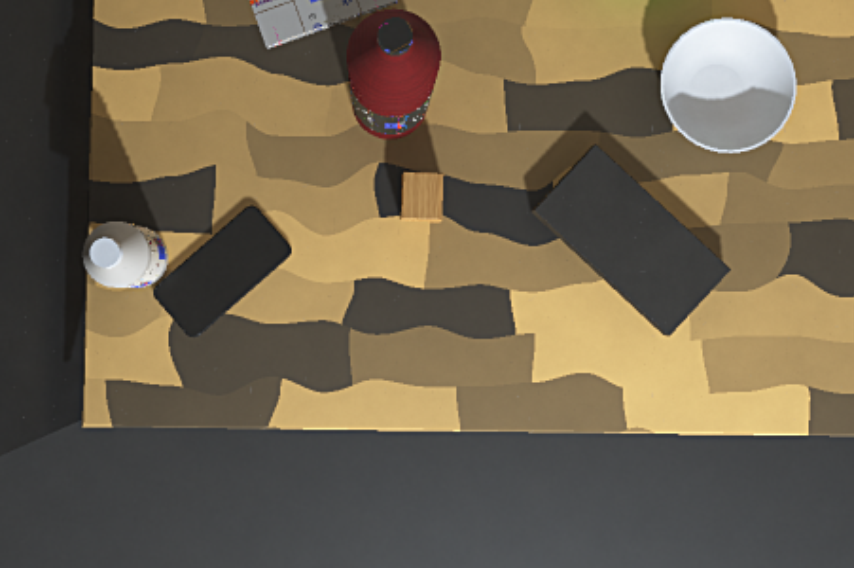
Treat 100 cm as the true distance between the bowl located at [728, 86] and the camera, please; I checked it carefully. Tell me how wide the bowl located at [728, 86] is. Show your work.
Depth: about 100.0 cm (given)
Endpoints: (661, 86), (796, 86)
Span in pixels = 796 - 661 = 135 px
Focal length: about 1020 px
Physical span = depth * span in pixels / focal length = 100.0 * 135 / 1020 = 13.2 cm
